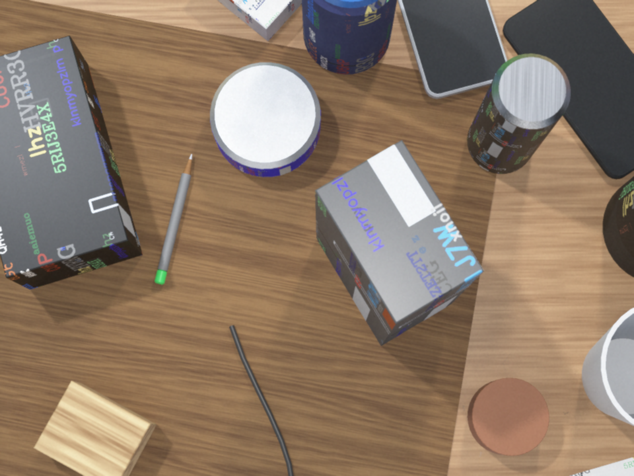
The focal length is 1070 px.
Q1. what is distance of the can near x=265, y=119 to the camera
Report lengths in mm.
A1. Around 816 mm

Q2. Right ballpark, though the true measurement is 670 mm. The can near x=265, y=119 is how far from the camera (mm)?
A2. 670 mm

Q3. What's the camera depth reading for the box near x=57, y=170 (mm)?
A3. Around 639 mm

